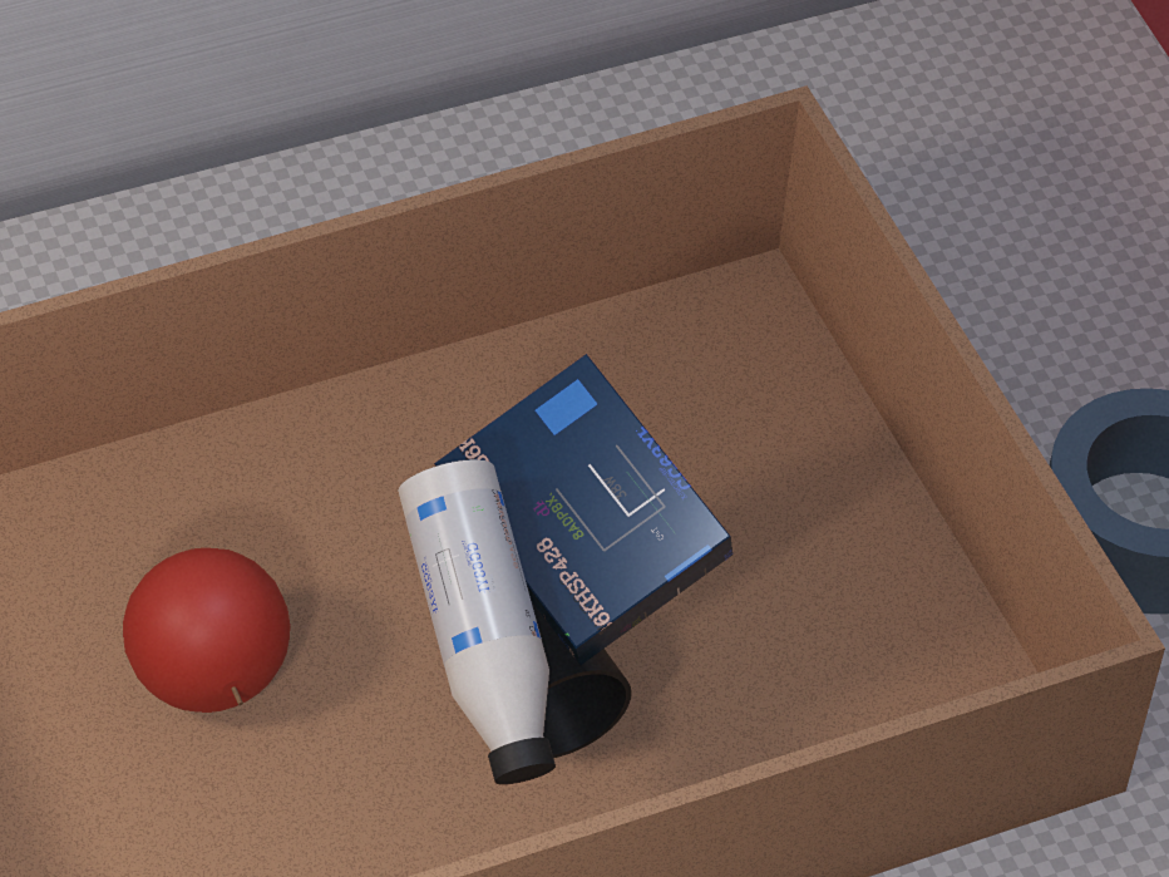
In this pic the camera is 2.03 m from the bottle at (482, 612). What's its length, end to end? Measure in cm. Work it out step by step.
Depth: about 203.0 cm (your figure)
Edge pixels: (443, 464), (526, 780)
Apparent size = sqrt((526 - 443)^2 + (780 - 464)^2) = 327 px
Focal length: about 4270 px
Physical size = depth * apparent size / focal length = 203.0 * 327 / 4270 = 15.5 cm
